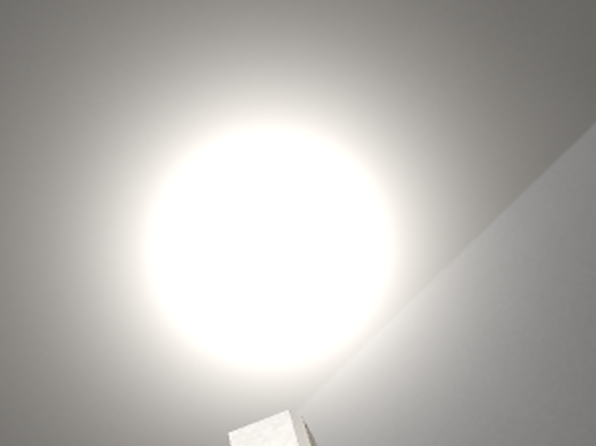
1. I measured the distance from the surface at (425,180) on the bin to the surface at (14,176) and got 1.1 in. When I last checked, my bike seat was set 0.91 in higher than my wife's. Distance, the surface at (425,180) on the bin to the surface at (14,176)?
1.1 in
